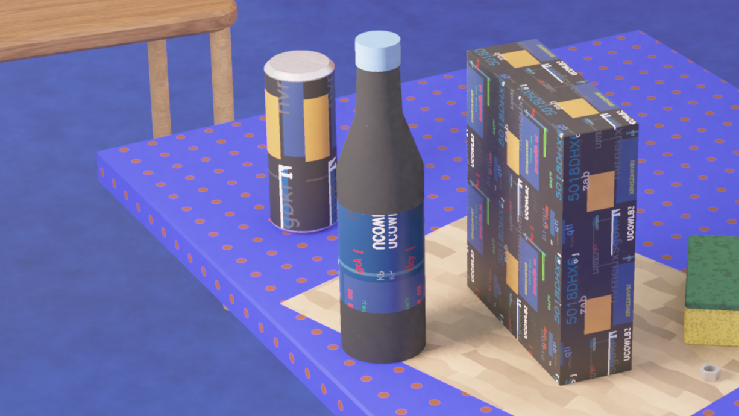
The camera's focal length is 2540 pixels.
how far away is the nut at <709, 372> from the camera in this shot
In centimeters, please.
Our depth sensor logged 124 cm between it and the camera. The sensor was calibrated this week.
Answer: 124
